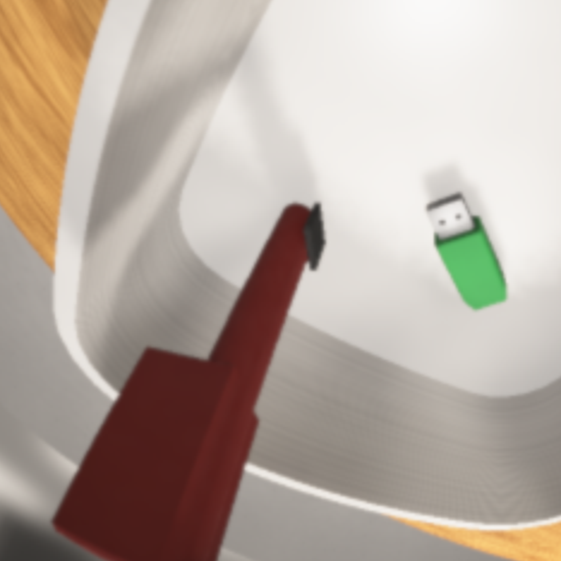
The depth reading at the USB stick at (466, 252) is 13.2 cm.
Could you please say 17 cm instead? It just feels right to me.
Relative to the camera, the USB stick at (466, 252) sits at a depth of 13.2 cm.
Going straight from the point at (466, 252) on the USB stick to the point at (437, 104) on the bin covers 4.8 cm.
